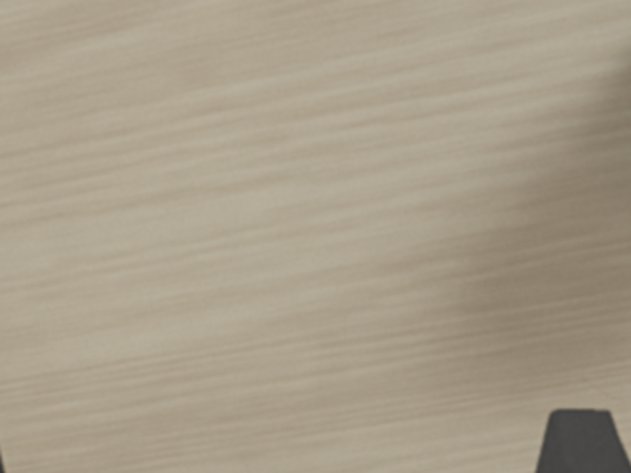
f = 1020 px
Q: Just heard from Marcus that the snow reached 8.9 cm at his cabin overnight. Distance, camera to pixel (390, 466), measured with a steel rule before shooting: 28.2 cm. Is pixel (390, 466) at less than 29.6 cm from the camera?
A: Yes.
